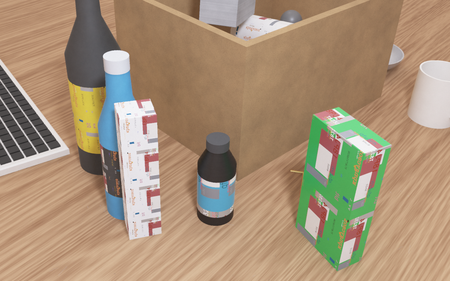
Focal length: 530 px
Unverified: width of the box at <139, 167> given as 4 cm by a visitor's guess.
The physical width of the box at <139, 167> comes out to 5 cm.
